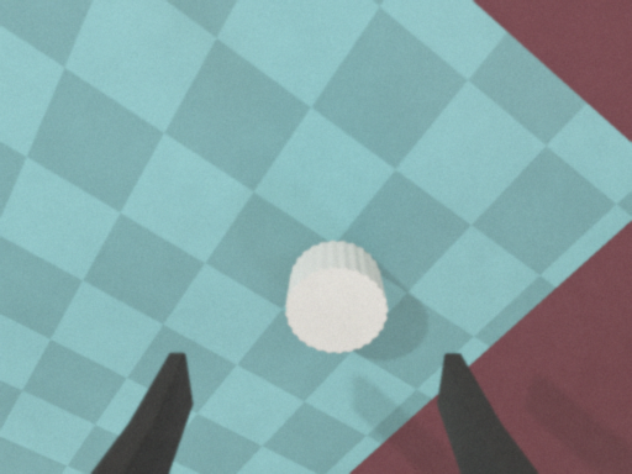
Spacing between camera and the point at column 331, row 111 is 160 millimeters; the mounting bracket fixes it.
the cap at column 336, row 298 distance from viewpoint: 166 millimeters
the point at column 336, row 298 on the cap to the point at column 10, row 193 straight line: 141 millimeters
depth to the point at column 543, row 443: 230 millimeters
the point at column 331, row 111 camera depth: 160 millimeters
